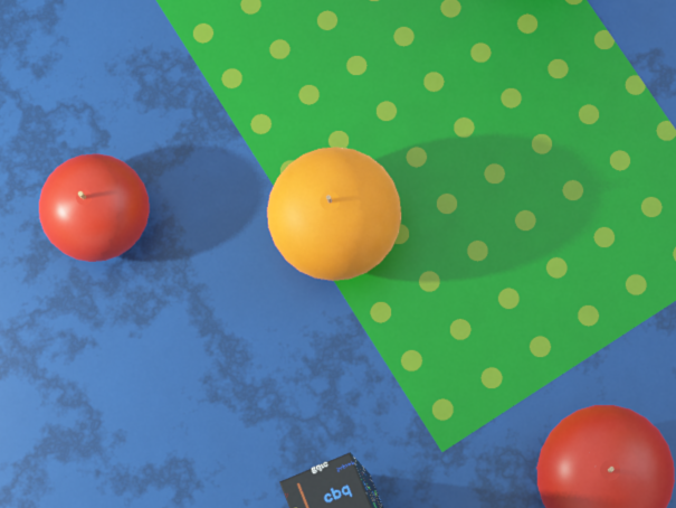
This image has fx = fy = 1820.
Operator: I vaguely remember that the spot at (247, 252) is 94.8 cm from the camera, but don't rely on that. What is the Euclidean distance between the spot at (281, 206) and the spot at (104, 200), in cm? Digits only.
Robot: 10.3
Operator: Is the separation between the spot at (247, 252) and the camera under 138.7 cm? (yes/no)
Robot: yes
